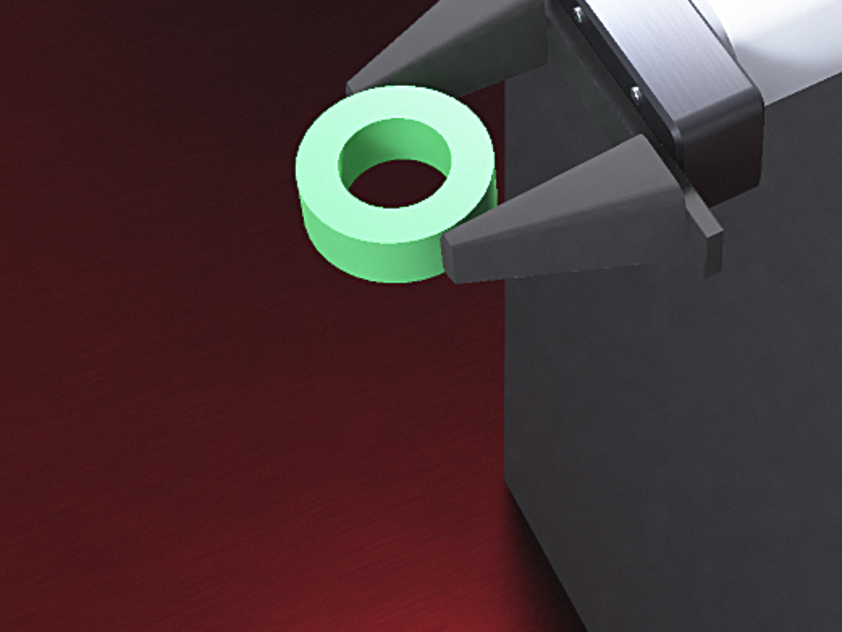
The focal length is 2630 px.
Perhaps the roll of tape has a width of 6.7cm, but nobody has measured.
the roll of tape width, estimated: 5.4cm
